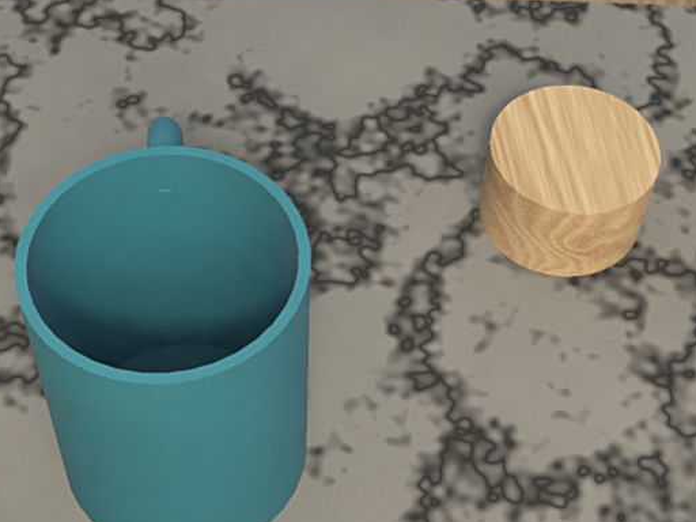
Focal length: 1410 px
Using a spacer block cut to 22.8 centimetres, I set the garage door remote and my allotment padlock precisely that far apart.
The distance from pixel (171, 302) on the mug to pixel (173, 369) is 2.6 centimetres.
